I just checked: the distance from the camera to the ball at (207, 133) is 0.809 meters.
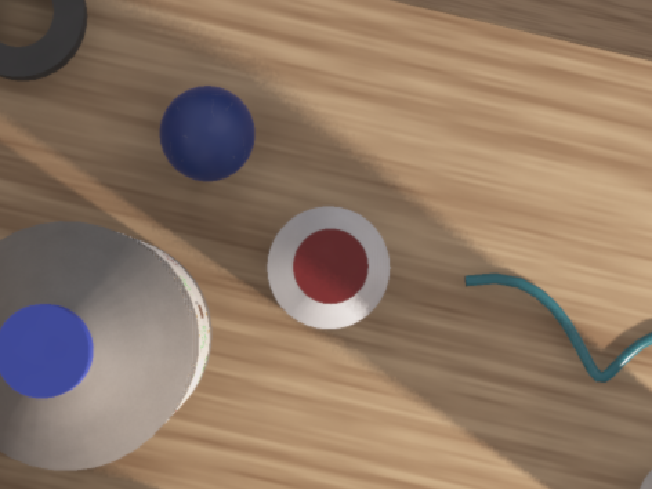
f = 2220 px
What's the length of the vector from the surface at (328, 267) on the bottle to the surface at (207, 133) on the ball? around 0.101 meters
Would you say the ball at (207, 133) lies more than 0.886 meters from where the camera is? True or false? false
